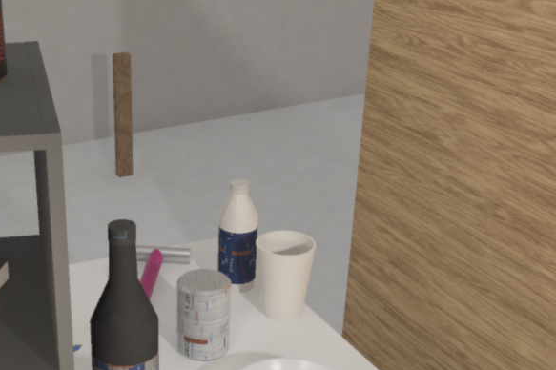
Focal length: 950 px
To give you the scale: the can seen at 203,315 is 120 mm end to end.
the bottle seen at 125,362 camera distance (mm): 982
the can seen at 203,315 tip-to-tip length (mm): 120
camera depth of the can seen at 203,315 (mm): 1220
